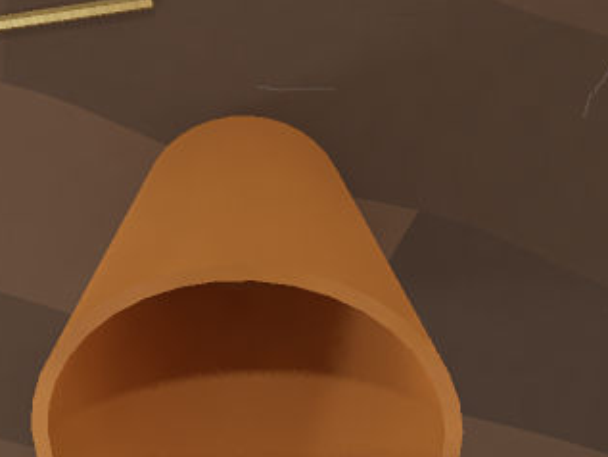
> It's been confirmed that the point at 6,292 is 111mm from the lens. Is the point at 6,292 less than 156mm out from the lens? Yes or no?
yes
